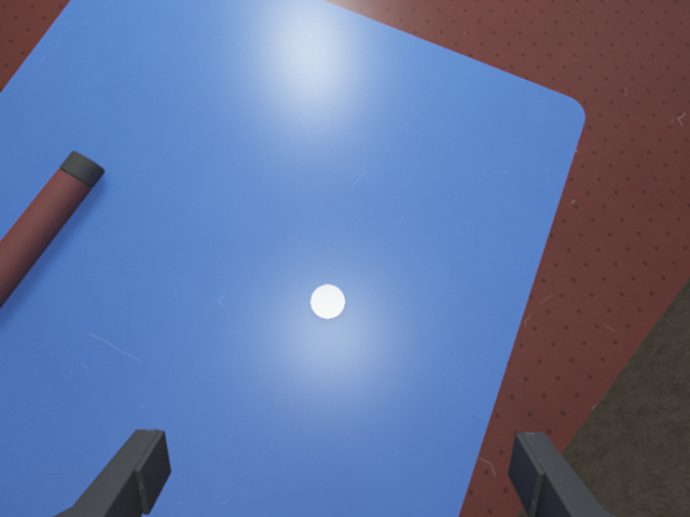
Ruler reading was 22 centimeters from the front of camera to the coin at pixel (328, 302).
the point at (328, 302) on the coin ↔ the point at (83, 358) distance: 14 centimeters
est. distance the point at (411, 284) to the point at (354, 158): 9 centimeters
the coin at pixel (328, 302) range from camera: 22 centimeters
